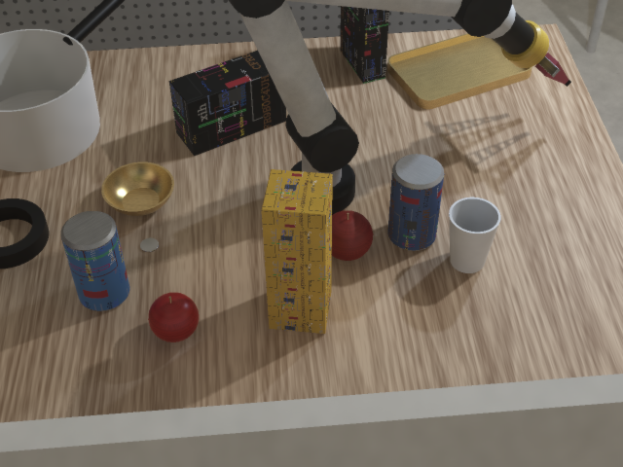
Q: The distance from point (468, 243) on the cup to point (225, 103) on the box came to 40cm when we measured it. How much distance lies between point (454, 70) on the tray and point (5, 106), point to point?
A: 68.3cm
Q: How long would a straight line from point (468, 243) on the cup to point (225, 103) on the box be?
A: The stated value is 40cm.
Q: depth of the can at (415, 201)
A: The depth is 113.9cm.
